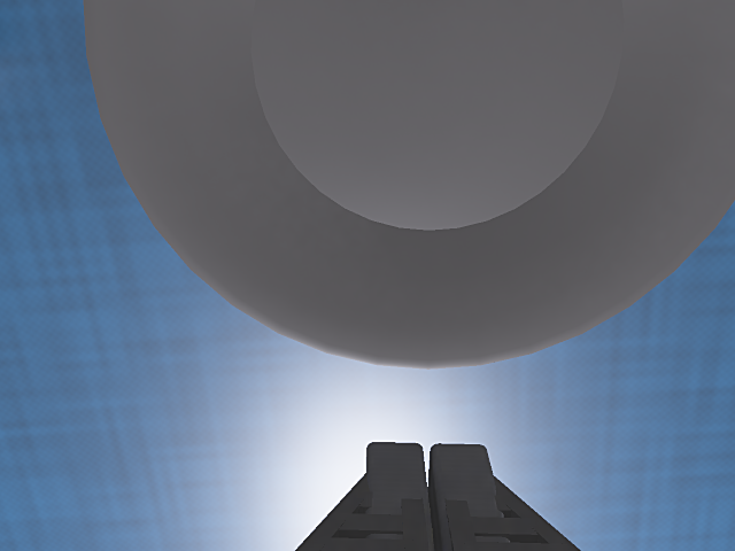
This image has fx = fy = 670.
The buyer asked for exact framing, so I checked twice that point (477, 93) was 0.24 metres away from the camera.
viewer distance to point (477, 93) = 0.24 metres
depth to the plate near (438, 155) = 0.25 metres
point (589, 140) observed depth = 0.25 metres
